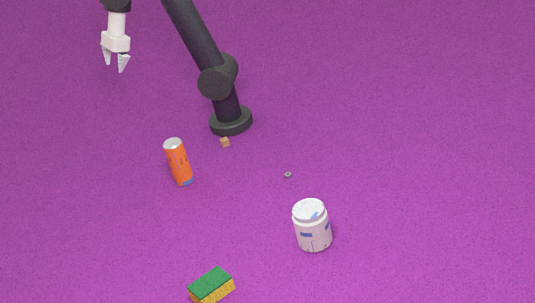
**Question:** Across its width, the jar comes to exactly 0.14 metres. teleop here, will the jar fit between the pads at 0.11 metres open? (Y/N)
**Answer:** N

